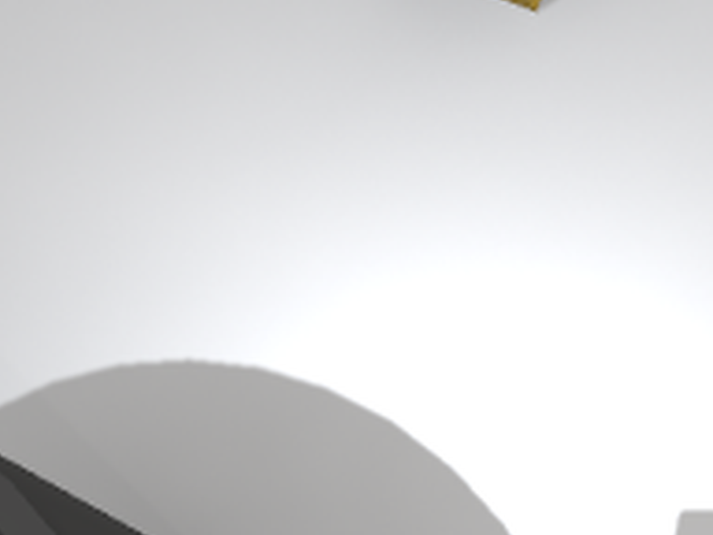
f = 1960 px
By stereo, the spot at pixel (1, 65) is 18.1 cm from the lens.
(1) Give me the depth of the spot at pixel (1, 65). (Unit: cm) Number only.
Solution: 18.1
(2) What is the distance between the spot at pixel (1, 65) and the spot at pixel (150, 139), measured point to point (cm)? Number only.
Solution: 1.6
